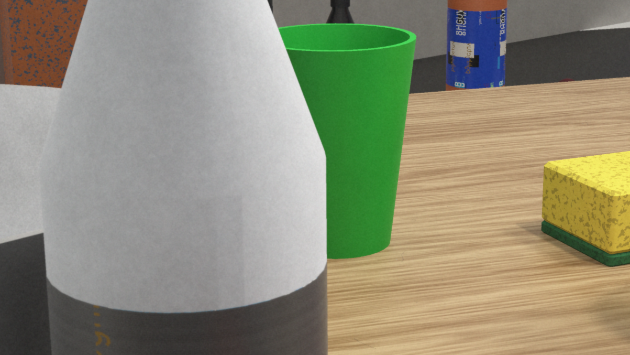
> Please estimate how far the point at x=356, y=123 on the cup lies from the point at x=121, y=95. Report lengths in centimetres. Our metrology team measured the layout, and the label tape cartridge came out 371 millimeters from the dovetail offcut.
35.5cm
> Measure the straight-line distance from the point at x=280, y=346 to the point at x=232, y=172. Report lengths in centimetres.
3.9cm
